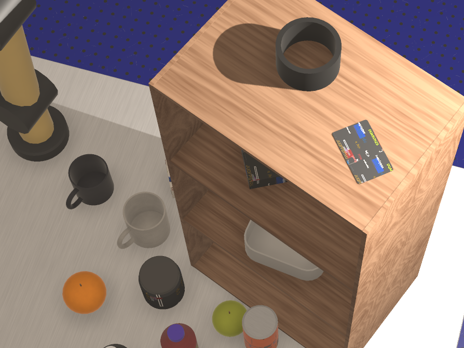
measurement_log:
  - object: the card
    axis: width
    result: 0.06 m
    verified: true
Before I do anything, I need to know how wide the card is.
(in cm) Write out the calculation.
Actual size = 6.0 cm (given)
There's nothing to calculate: the width is 6.0 cm.
